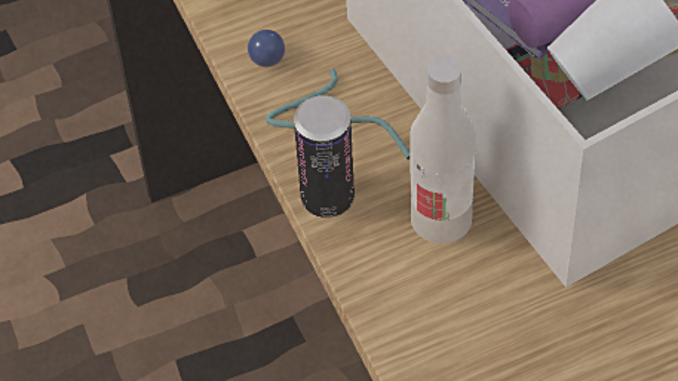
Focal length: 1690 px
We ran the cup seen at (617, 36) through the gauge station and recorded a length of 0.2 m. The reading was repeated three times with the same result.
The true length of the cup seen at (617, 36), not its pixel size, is 0.2 m.
